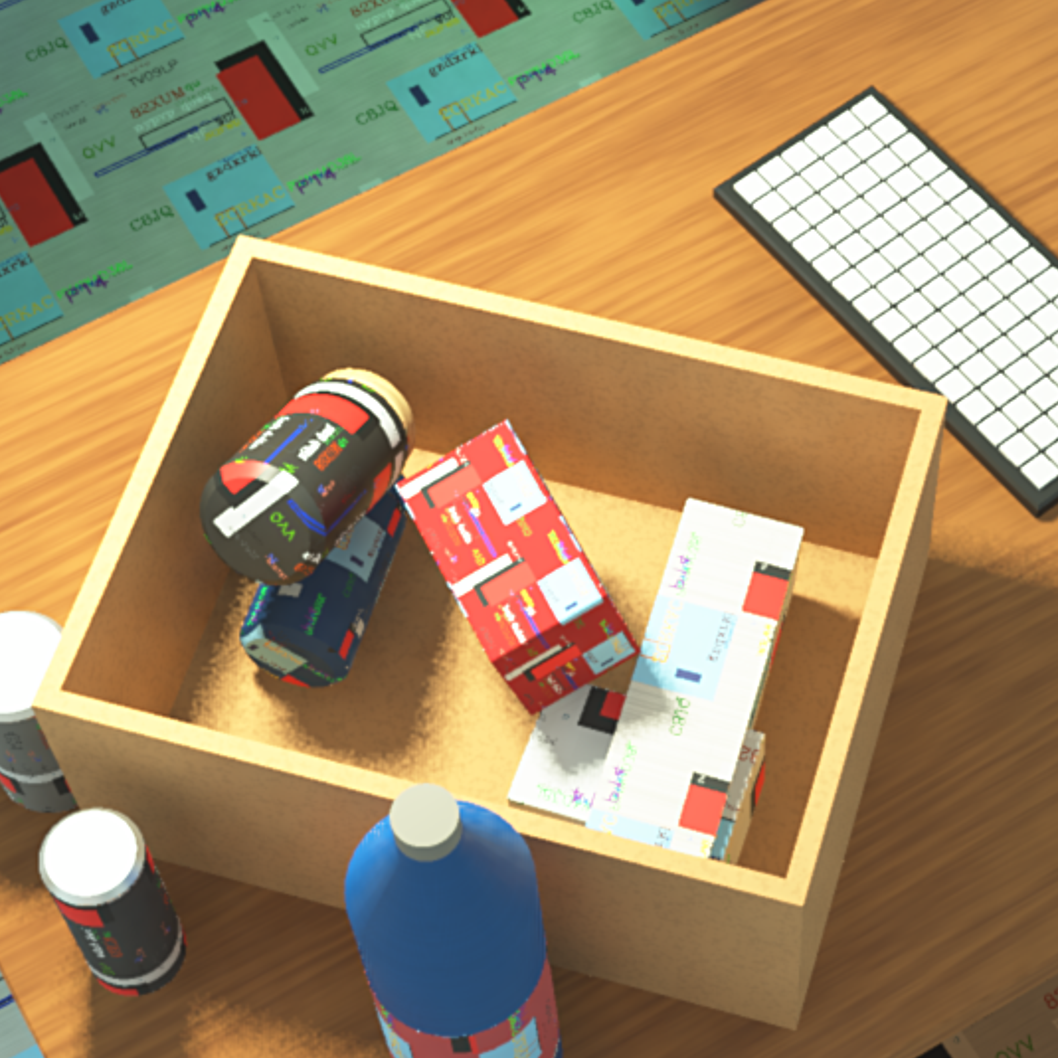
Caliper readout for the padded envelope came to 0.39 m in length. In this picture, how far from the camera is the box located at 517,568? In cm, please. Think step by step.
True span ≈ 14.2 cm
Edges: (449, 452), (582, 684)
Span in pixels = √((582 − 449)² + (684 − 452)²) = 267 px
Focal length ≈ 2810 px
Depth = focal length × true span / span in pixels = 2810 × 14.2 / 267 = 149.4 cm
